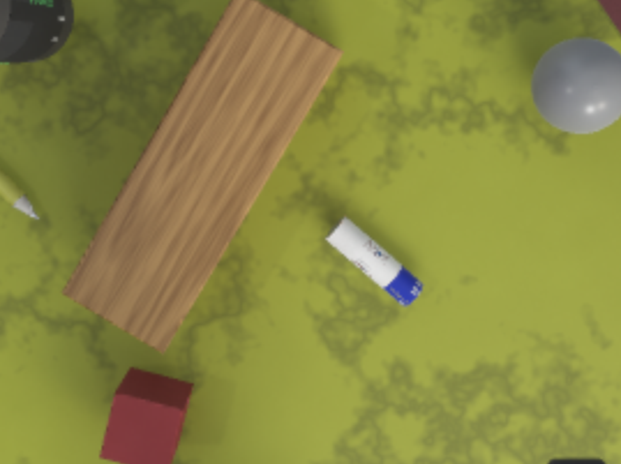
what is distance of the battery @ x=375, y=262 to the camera approximately 40cm
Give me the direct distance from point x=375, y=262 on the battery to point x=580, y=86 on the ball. approximately 12cm
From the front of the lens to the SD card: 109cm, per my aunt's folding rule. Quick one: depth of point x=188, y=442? approximately 44cm
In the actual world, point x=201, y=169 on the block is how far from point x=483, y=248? approximately 14cm
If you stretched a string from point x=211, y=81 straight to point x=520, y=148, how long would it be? approximately 15cm
